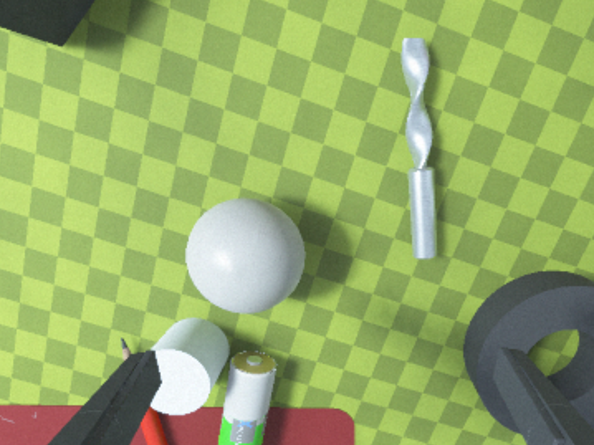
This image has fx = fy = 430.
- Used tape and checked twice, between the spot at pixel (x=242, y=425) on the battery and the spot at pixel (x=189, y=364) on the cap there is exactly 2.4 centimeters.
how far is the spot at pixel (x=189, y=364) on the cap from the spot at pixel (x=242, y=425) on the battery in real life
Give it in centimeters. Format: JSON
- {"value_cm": 2.4}
